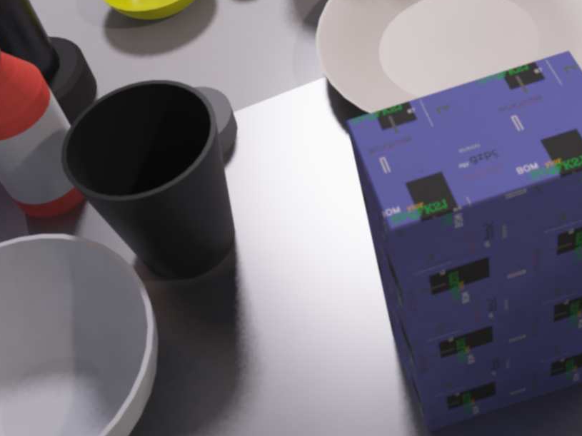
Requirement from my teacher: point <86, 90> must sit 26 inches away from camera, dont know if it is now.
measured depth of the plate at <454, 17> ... 26.8 inches
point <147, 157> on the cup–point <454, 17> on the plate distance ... 10 inches
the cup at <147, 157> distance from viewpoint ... 23.4 inches
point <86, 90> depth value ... 27.3 inches
